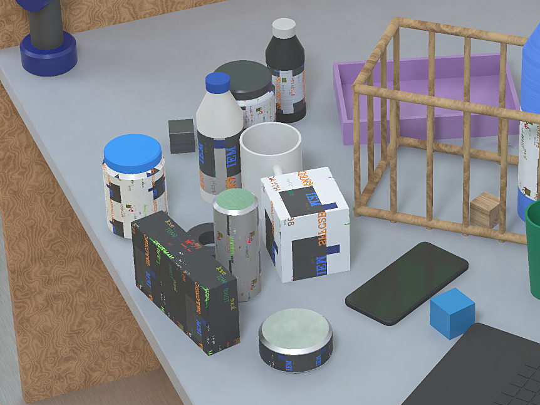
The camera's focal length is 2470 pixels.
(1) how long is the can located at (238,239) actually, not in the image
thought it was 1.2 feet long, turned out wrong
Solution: about 0.5 feet
